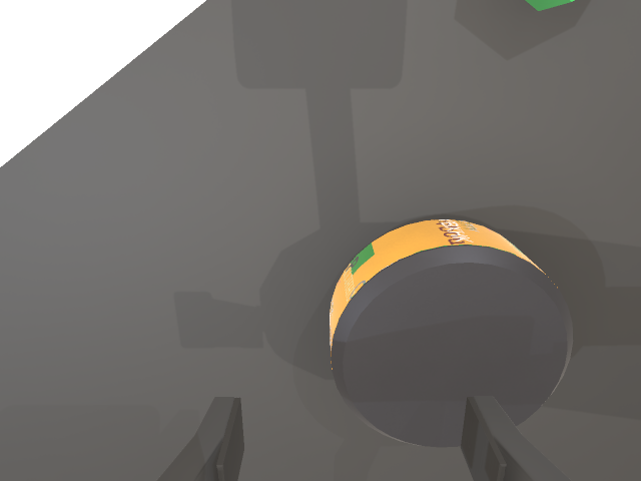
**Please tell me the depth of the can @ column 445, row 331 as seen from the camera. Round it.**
Roughly 14 centimetres.

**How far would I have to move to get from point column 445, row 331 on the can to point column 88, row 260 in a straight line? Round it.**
Roughly 14 centimetres.

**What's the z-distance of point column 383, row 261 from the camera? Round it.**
Roughly 14 centimetres.

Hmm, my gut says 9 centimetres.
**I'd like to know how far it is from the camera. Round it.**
Roughly 14 centimetres.

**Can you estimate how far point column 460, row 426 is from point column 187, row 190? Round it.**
Roughly 13 centimetres.

